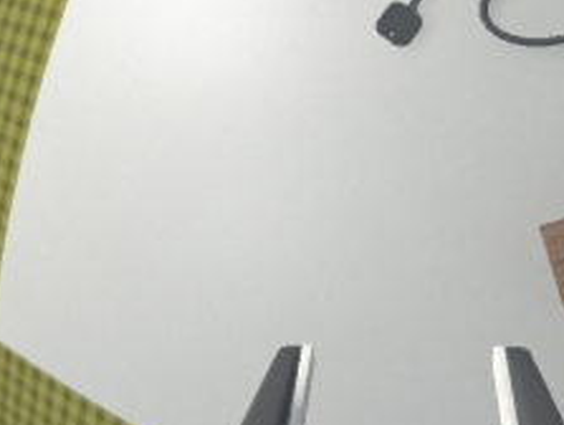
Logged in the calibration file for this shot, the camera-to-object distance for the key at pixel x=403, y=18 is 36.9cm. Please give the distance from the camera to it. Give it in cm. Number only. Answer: 36.9
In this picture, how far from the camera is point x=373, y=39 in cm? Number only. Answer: 38
